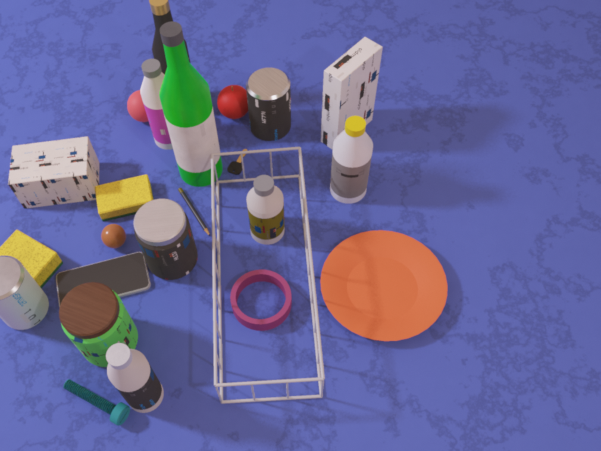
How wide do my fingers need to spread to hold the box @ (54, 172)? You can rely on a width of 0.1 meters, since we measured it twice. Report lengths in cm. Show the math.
True size = 10.0 cm (as stated)
There's nothing to calculate: the width is 10.0 cm.
